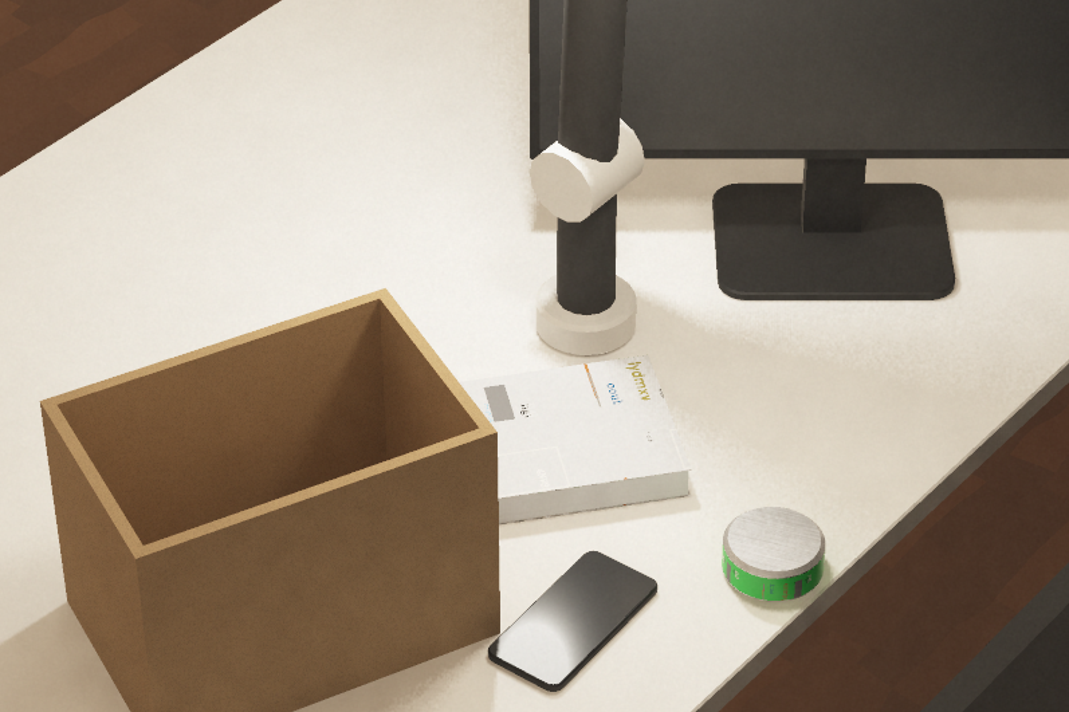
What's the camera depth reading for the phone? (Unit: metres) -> 2.52
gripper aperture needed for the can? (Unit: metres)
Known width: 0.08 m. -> 0.08
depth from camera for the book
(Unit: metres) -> 2.55
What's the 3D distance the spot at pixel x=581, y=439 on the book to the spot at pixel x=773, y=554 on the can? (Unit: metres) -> 0.2
